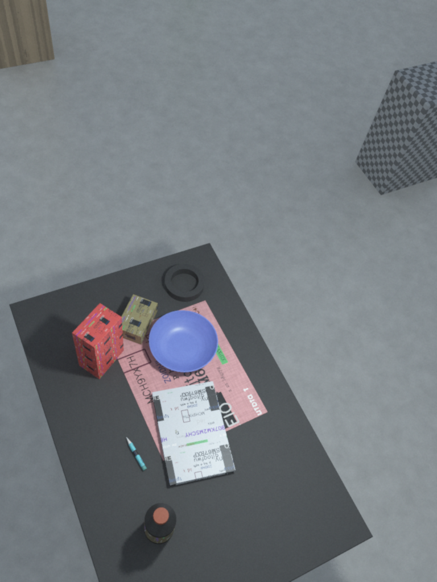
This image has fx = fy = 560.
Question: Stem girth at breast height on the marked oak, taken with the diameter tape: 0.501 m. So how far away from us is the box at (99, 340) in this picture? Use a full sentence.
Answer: The box at (99, 340) is at a depth of 1.249 m.

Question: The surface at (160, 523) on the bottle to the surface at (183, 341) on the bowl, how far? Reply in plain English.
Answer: Straight-line distance, the surface at (160, 523) on the bottle to the surface at (183, 341) on the bowl: 0.49 m.

